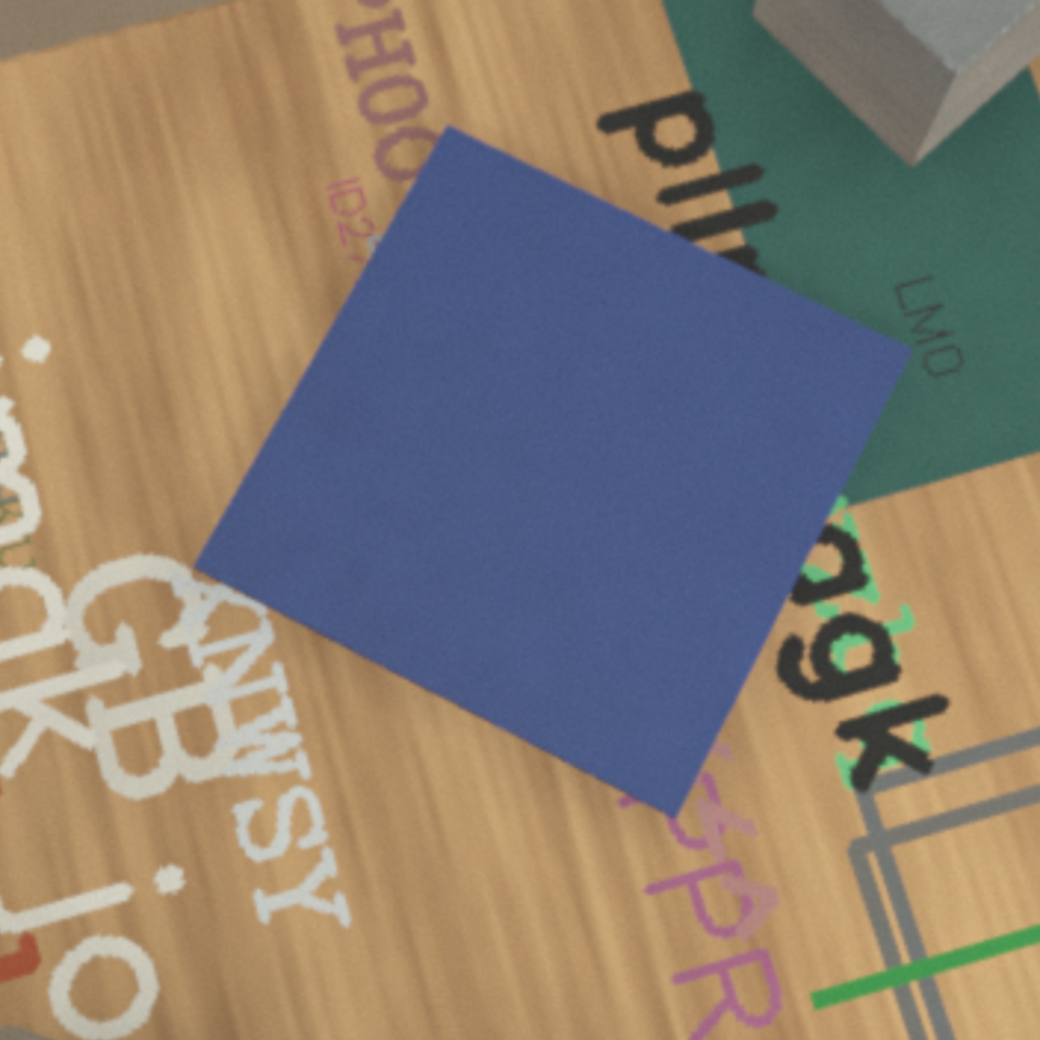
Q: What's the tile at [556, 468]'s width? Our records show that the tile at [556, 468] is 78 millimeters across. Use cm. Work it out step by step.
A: Physical span ≈ 7.8 cm (as stated)
No estimate is needed, so the answer is 7.8 cm.
